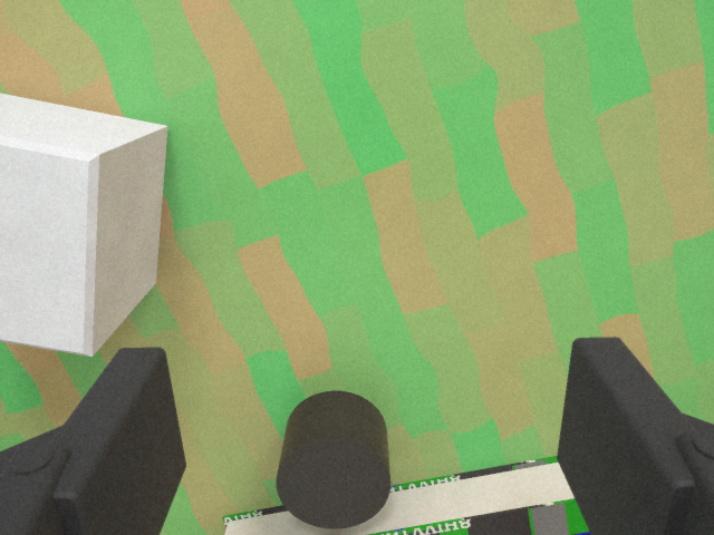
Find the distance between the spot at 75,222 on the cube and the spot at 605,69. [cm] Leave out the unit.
13.4
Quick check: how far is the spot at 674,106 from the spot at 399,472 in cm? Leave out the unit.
14
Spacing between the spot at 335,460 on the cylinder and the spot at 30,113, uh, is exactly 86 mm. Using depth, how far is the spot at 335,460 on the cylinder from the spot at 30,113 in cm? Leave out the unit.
8.6
